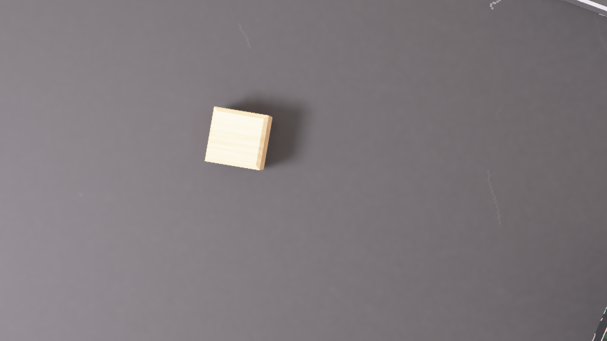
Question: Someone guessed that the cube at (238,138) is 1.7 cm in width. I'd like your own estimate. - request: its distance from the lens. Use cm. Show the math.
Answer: True span ≈ 2.1 cm
Endpoints: (209, 133), (267, 143)
Span in pixels = sqrt((267 - 209)^2 + (143 - 133)^2) = 59 px
Focal length ≈ 1060 px
Distance from the camera = focal length * true span / span in pixels = 1060 * 2.1 / 59 = 37.7 cm
